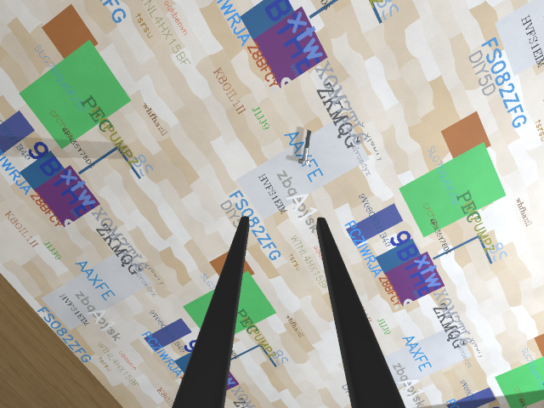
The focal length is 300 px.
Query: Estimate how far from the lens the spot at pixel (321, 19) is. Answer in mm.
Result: 213 mm
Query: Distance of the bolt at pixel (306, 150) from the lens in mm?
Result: 230 mm
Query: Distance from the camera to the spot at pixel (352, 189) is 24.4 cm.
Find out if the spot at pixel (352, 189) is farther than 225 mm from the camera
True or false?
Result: true
